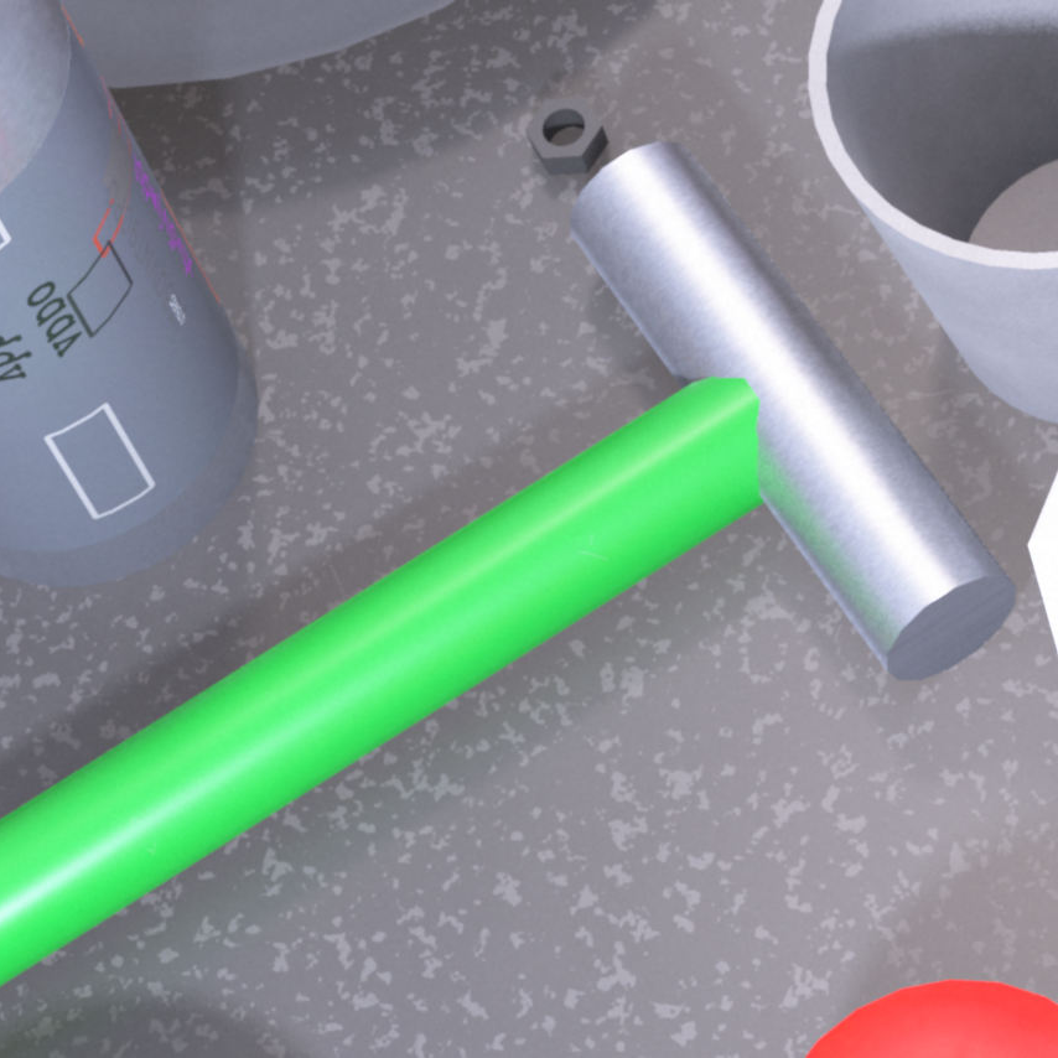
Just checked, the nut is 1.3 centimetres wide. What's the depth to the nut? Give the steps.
Physical span = 1.3 cm (from the question)
Endpoints: (538, 154), (596, 117)
Span in pixels = √((596 − 538)² + (154 − 117)²) = 69 px
Focal length ≈ 5340 px
Depth = focal length × physical span / span in pixels = 5340 × 1.3 / 69 = 100.6 cm
